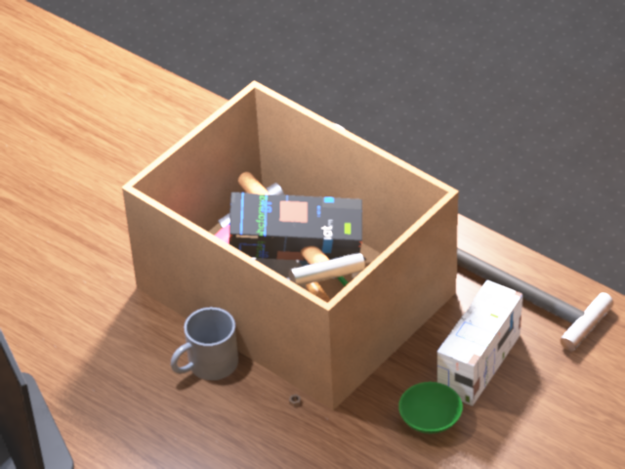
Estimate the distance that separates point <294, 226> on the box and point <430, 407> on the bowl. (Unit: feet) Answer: 1.1 feet
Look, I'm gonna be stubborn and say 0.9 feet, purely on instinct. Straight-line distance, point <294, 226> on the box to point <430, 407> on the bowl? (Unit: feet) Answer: 1.1 feet
